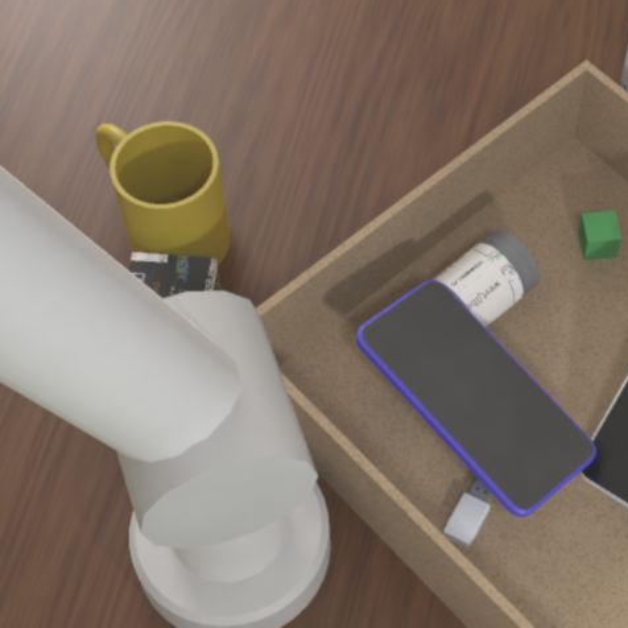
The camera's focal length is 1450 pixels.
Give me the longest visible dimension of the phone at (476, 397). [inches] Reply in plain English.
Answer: close to 5.7 in
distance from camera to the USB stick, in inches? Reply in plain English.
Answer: About 33.4 in from the camera.
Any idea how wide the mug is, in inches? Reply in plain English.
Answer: Something like 2.5 in.
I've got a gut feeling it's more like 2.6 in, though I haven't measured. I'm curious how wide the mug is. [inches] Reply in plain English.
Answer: Somewhere near 2.5 in.
